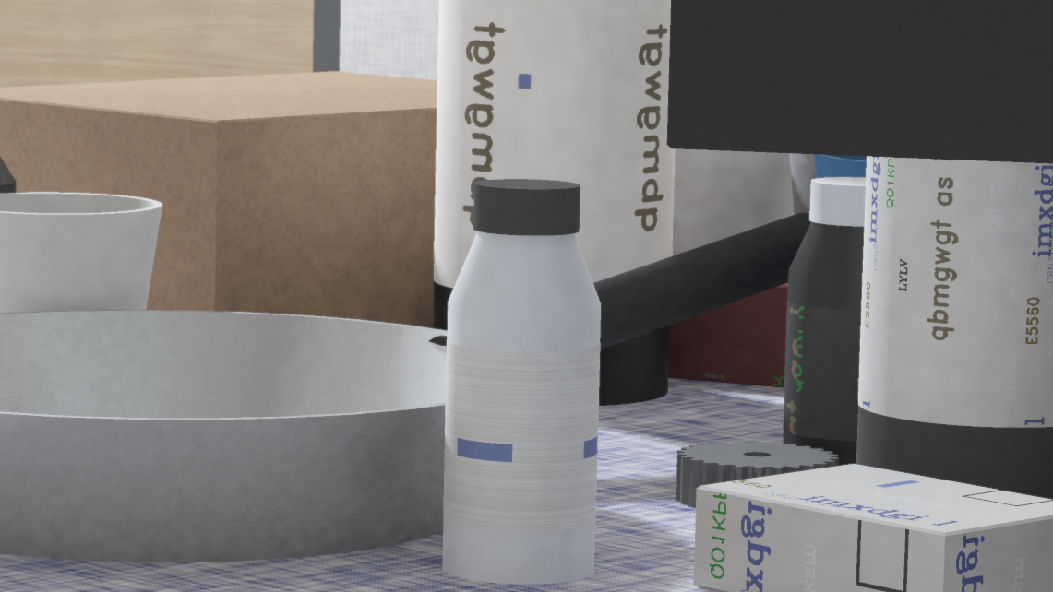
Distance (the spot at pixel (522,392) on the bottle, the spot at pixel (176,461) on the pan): 9.9 cm
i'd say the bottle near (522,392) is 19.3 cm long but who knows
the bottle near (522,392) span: 11.3 cm
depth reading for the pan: 113.5 cm
